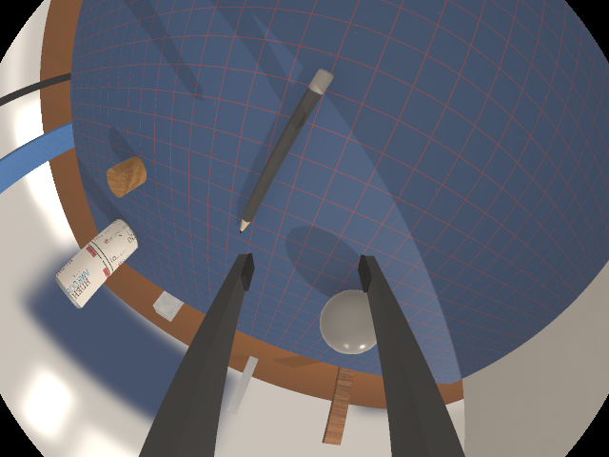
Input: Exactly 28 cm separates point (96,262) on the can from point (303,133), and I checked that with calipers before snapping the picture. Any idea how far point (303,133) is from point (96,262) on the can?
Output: 28 cm
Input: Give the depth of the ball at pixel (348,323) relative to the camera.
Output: roughly 14.8 cm
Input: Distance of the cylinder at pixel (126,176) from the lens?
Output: roughly 14.9 cm
